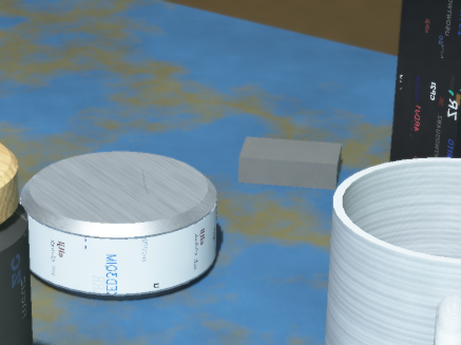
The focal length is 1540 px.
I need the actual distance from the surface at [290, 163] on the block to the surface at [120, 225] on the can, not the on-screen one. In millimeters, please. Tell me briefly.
Somewhere around 144 mm.
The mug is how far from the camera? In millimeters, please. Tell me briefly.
Roughly 499 mm.
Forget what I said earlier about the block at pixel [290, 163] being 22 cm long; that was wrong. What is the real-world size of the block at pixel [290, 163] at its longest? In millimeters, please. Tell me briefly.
Around 48 mm long.
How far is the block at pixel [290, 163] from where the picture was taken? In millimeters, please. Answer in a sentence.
It's about 743 mm away.
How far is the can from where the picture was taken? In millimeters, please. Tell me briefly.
Maybe 629 mm.
